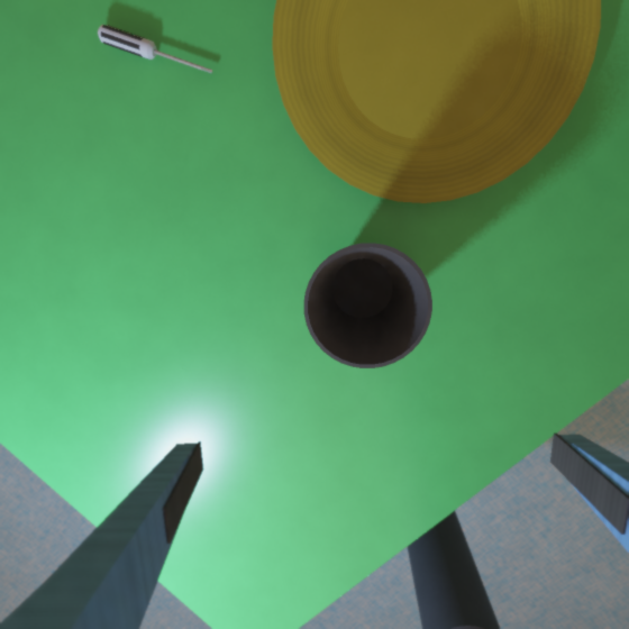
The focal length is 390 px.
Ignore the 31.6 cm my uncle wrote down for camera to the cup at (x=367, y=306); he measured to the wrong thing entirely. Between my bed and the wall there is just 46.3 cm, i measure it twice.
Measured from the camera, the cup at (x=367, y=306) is 38.3 cm away.
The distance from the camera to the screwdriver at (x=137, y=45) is 34.4 cm.
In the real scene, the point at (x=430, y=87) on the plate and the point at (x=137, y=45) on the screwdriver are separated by 25.9 cm, point to point.
